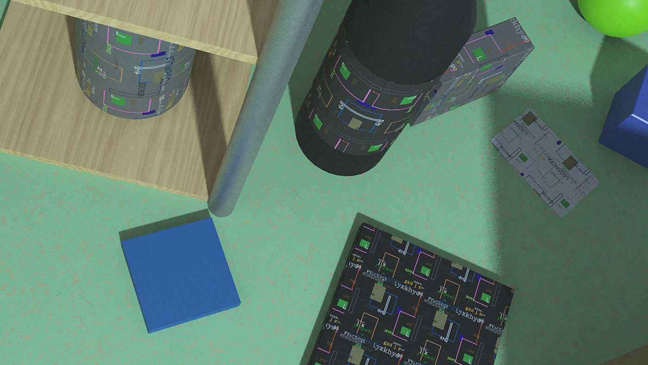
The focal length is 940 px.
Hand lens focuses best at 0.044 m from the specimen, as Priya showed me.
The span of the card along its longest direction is 0.086 m.
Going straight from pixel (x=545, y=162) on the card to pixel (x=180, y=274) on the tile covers 0.319 m.
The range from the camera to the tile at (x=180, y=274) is 0.657 m.
